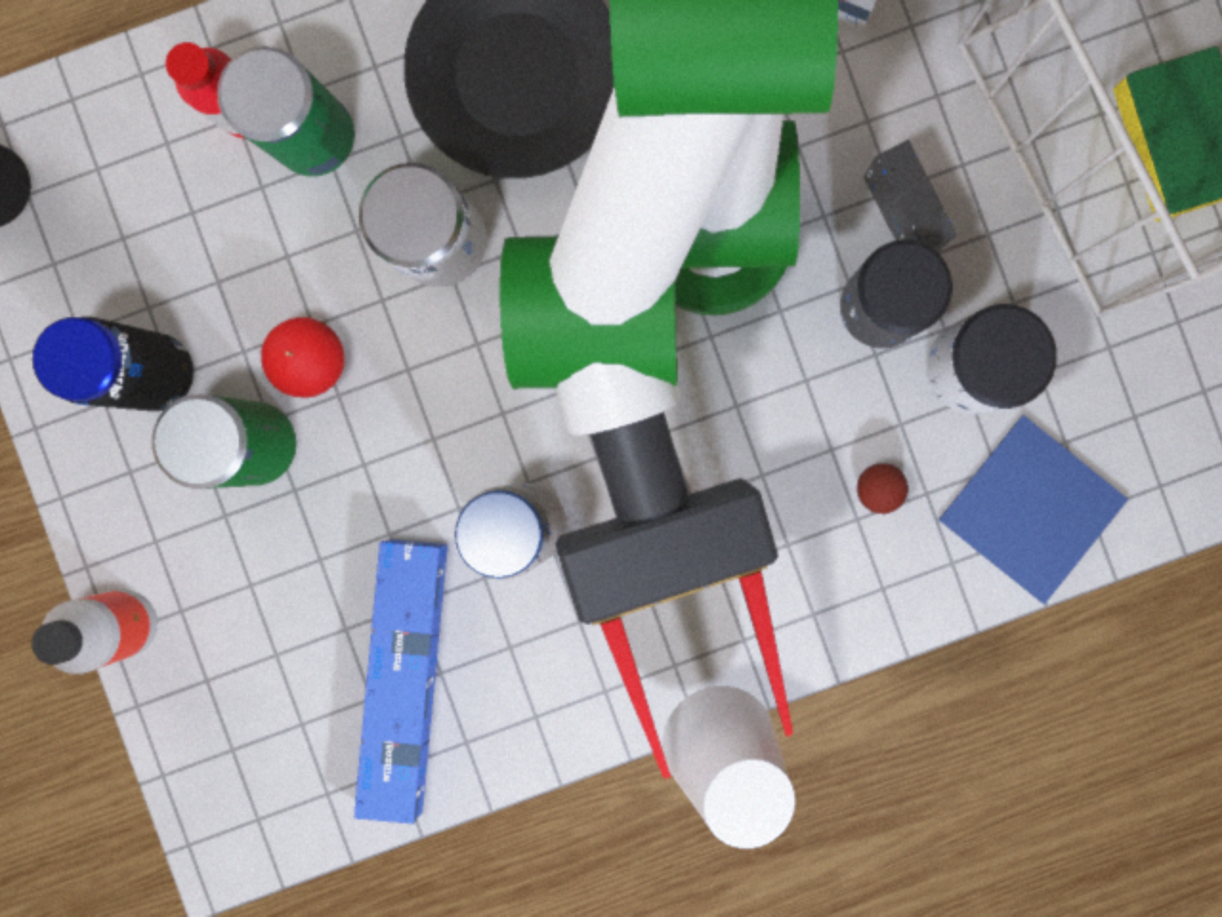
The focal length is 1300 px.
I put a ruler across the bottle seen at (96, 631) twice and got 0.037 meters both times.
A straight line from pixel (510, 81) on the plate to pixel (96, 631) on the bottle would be 0.384 meters long.
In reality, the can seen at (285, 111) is 0.046 meters wide.
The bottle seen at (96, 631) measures 0.037 meters across.
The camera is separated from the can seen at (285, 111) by 0.673 meters.
